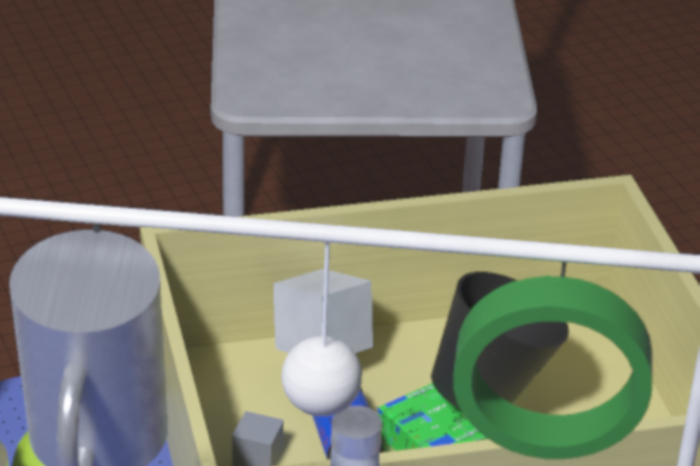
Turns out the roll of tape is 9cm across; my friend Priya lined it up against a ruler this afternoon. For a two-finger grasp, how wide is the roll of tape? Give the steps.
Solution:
Physical size ~ 9.0 cm (given)
So the width is 9.0 cm.
